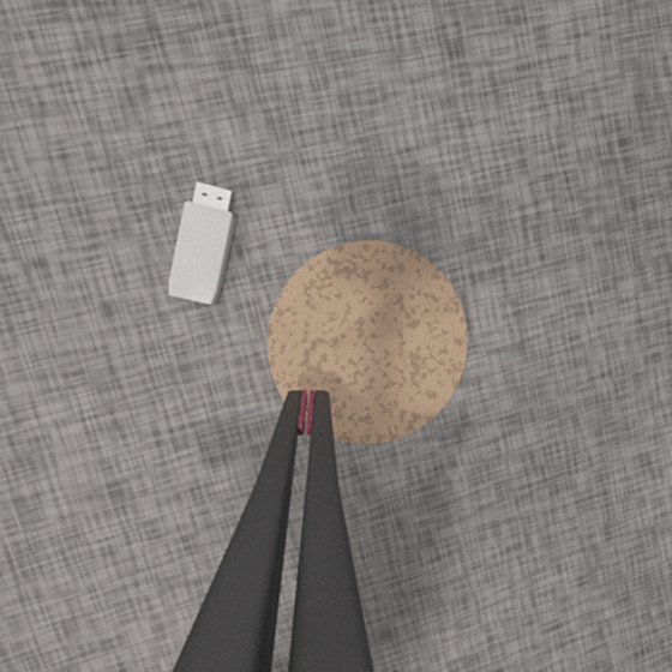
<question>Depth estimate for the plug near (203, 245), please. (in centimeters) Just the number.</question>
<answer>14</answer>
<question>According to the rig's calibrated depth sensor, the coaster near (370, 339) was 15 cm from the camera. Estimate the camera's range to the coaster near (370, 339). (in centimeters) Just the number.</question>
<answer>15</answer>
